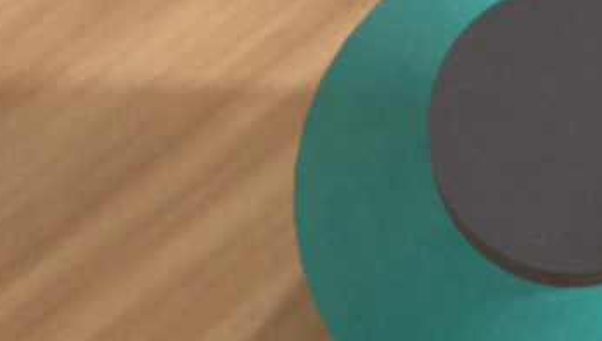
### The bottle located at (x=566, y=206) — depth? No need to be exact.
about 24 centimeters

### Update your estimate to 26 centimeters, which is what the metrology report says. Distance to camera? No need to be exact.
26 centimeters

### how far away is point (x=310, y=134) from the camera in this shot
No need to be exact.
about 31 centimeters

